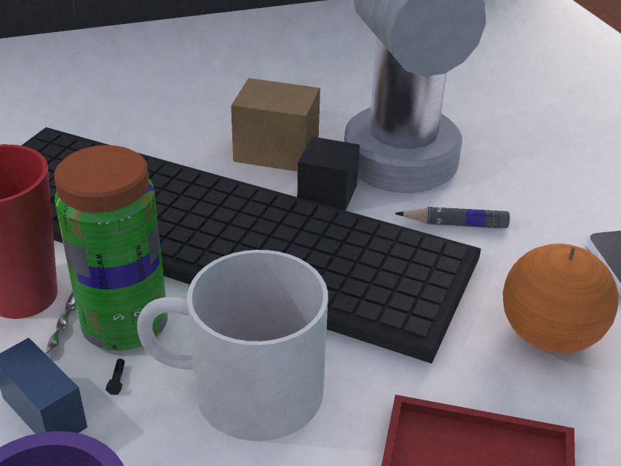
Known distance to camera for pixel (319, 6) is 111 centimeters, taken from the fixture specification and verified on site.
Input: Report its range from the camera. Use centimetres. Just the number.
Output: 111
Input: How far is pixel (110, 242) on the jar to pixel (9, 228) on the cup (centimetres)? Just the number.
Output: 8.3
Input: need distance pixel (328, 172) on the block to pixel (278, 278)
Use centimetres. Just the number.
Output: 17.9
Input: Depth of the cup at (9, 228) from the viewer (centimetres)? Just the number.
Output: 58.1
